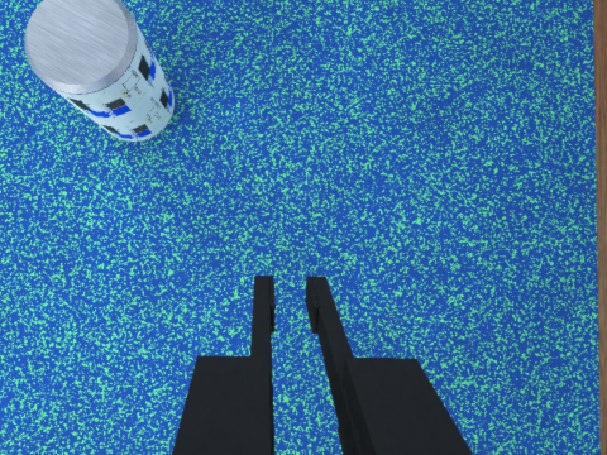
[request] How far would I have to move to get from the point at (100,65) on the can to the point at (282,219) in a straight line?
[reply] about 187 mm
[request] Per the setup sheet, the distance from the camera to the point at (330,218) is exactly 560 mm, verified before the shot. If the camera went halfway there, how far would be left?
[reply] 280 mm
